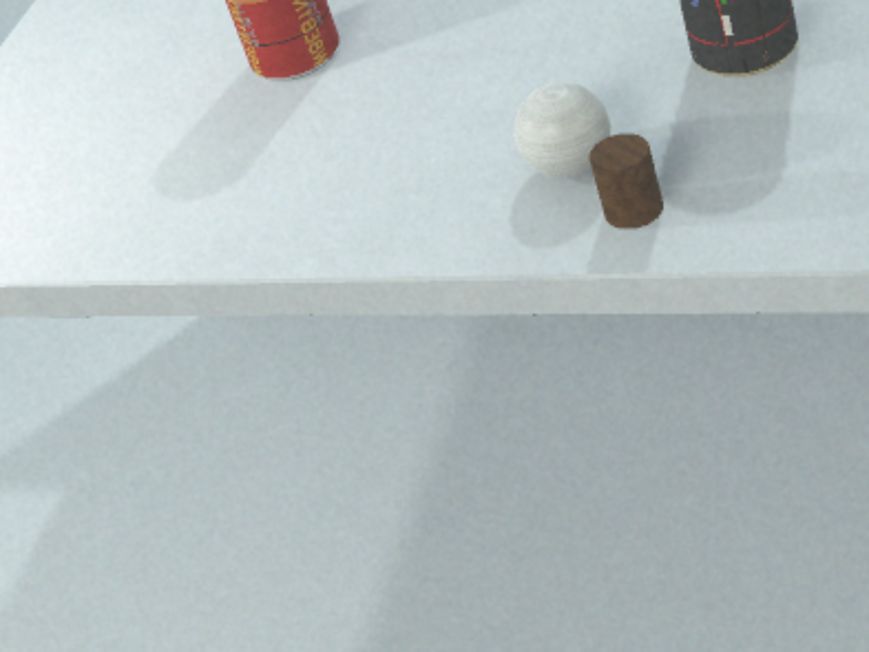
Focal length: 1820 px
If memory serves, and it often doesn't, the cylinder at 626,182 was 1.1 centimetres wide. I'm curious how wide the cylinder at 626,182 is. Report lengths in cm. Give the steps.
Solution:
Depth ~ 101.5 cm
Endpoints: (597, 188), (654, 174)
Apparent size = sqrt((654 - 597)**2 + (188 - 174)**2) = 59 px
True size = depth * apparent size / focal length = 101.5 * 59 / 1820 = 3.3 cm
